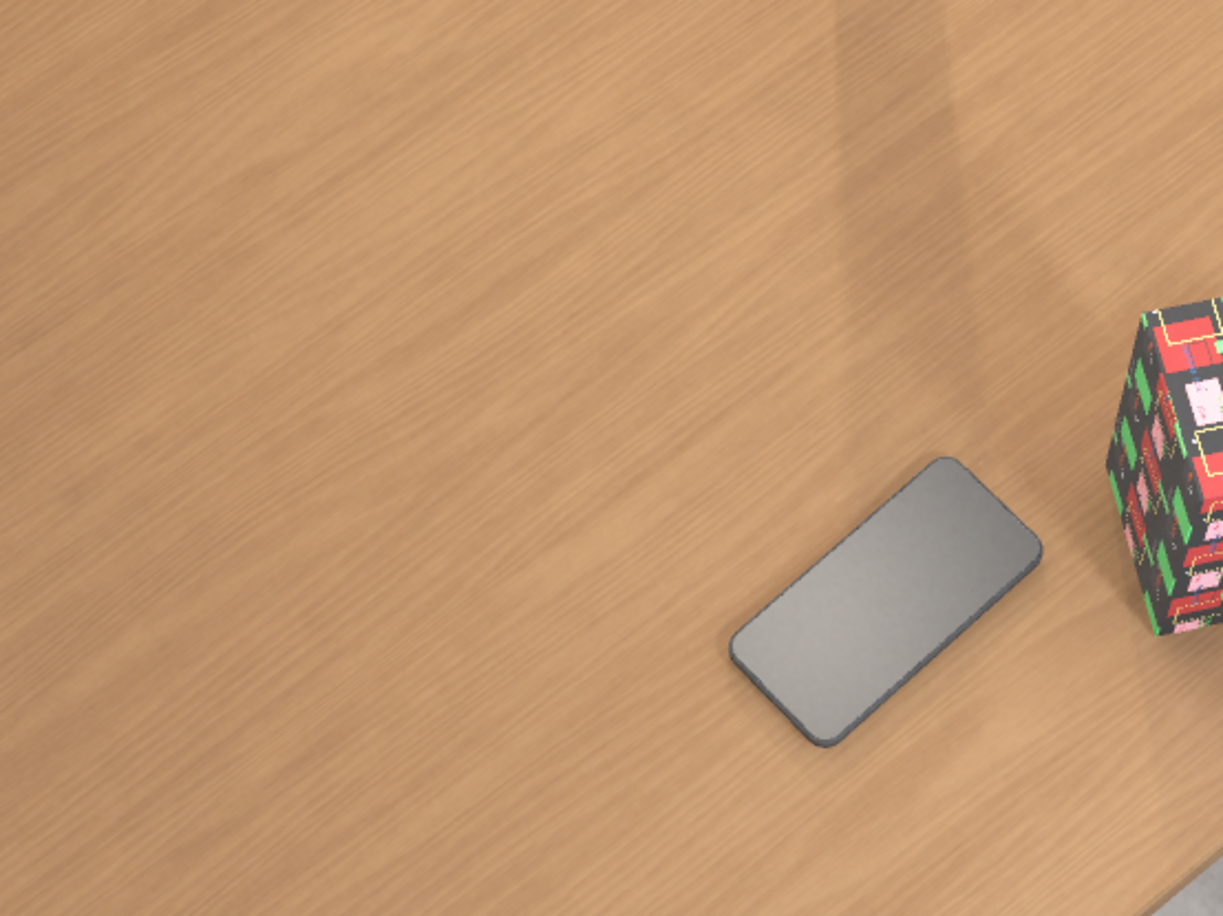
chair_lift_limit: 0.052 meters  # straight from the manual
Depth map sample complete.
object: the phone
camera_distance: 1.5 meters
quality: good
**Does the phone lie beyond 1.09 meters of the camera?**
Yes.

